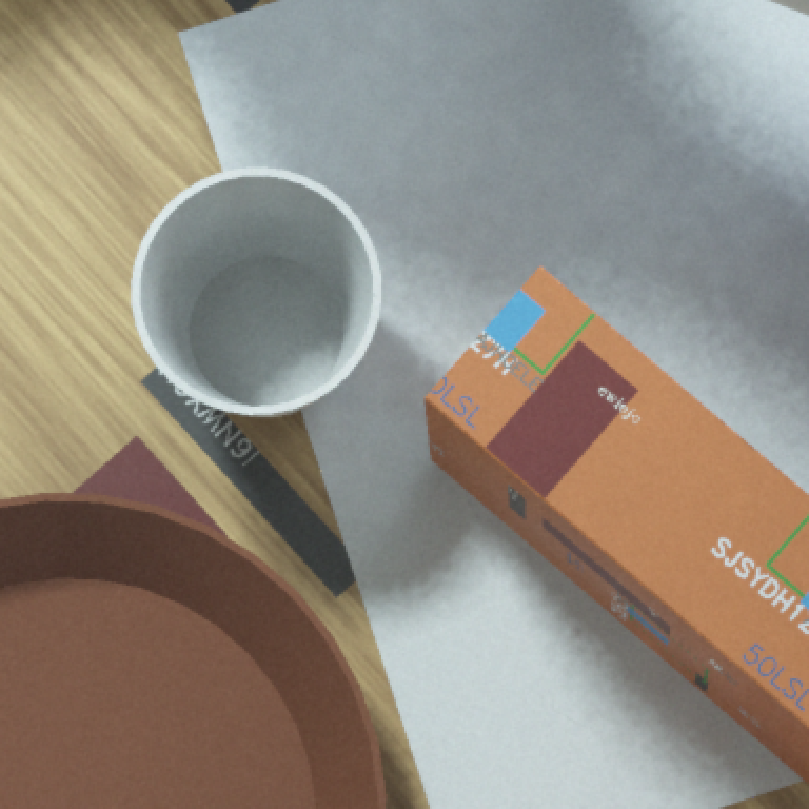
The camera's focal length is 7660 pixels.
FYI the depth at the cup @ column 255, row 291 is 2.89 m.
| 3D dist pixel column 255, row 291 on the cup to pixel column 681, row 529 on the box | 0.25 m |
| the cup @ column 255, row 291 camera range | 2.89 m |
